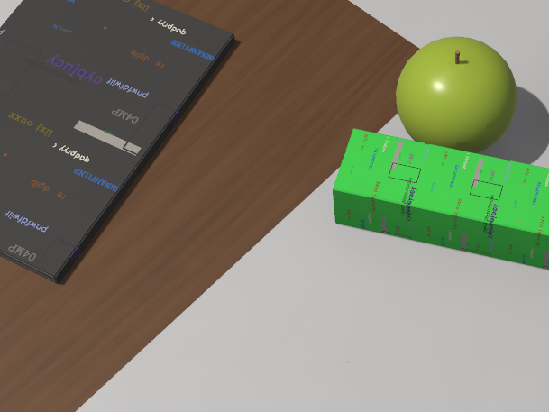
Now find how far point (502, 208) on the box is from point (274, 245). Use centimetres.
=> 14.4 centimeters
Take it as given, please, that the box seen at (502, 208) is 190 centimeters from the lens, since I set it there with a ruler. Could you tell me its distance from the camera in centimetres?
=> 190 centimeters
